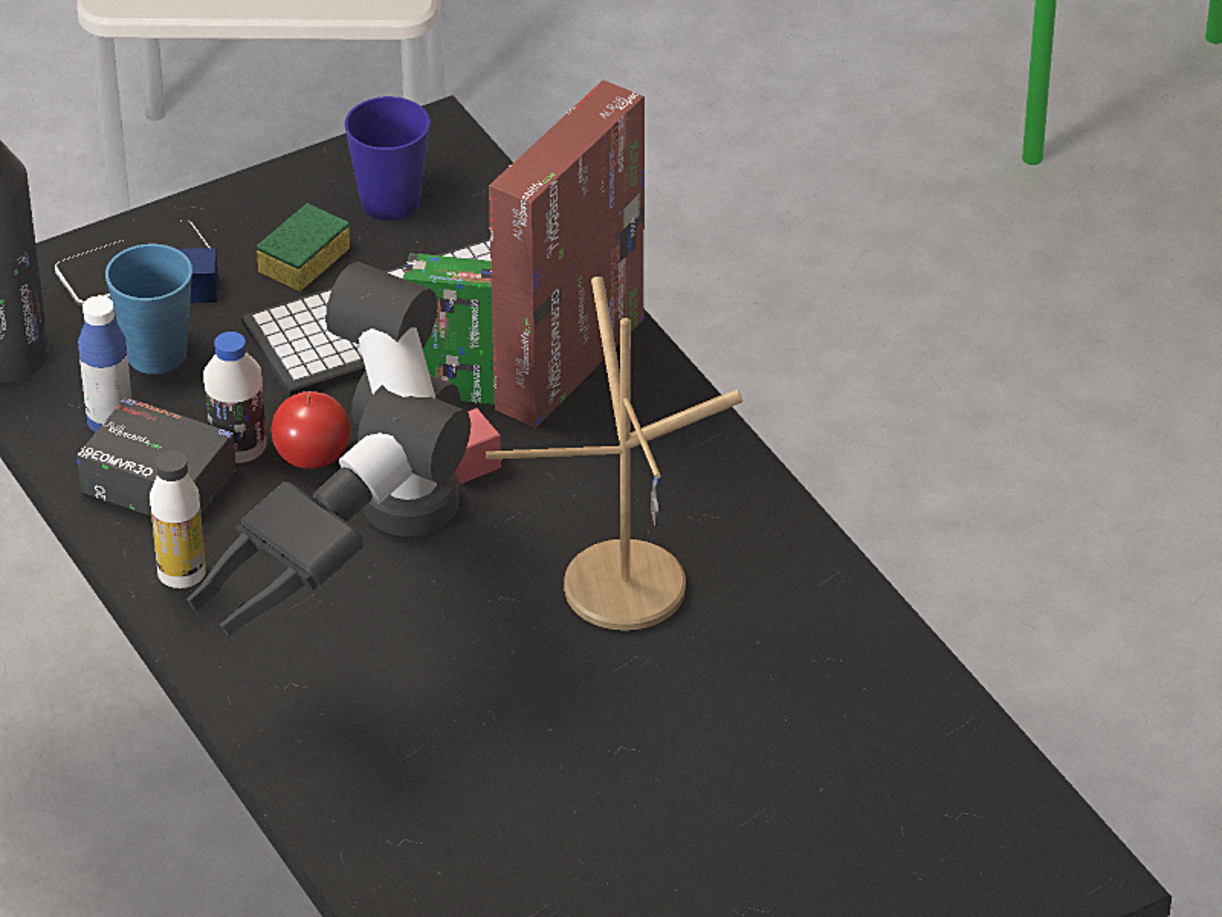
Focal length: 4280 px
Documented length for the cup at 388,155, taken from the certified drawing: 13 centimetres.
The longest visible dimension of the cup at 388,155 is 13 centimetres.
